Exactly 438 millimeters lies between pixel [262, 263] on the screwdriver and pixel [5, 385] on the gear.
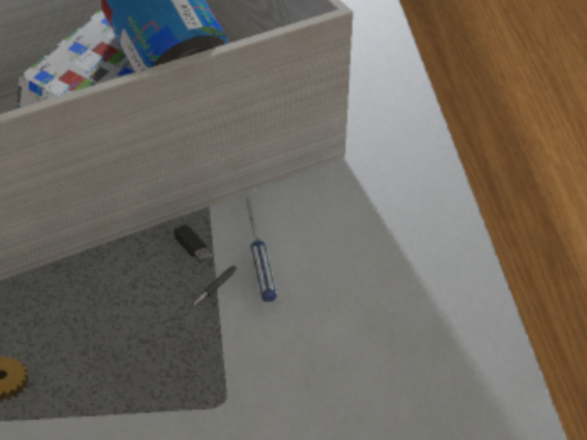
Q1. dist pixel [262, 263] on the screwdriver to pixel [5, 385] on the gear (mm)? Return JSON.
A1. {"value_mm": 438}

